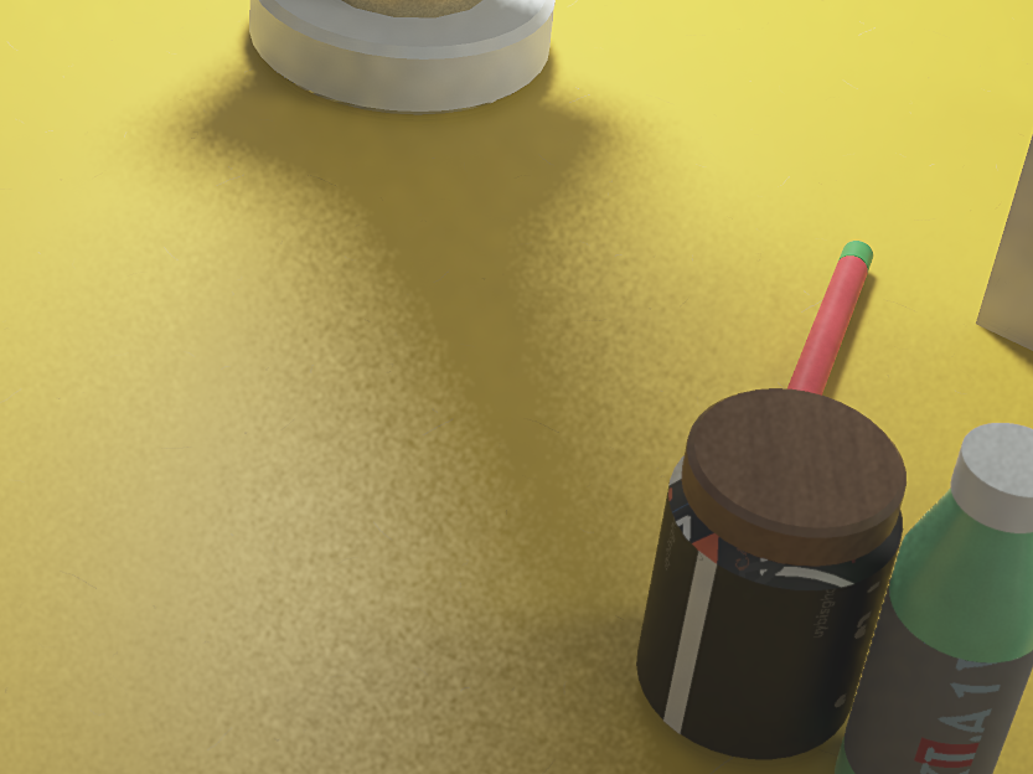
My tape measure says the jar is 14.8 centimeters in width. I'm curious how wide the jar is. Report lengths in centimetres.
14.8 centimeters
